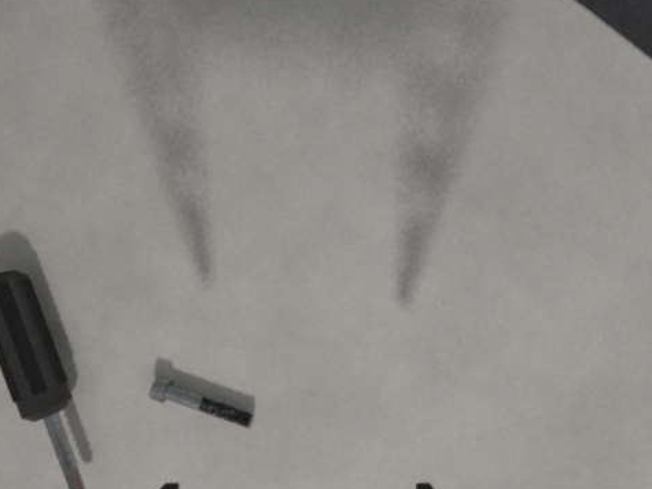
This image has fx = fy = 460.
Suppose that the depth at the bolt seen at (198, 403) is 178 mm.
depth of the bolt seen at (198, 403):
178 mm
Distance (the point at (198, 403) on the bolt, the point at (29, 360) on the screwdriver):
65 mm
